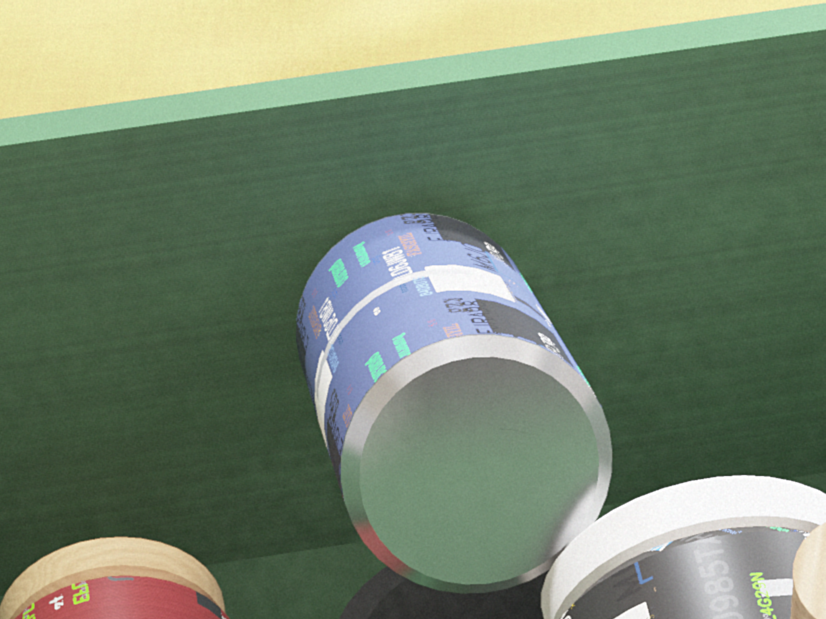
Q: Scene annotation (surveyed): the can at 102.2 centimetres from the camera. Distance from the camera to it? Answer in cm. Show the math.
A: Distance from the camera ≈ 102.2 cm, as given
Answer: 102.2 cm
